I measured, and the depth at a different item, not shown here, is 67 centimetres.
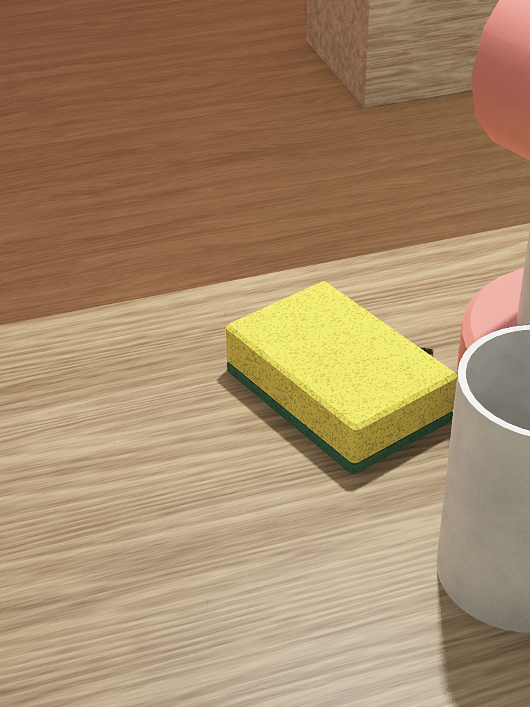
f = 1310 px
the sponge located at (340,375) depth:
63.8 centimetres
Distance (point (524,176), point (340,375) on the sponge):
186.8 centimetres
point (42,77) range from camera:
274.7 centimetres
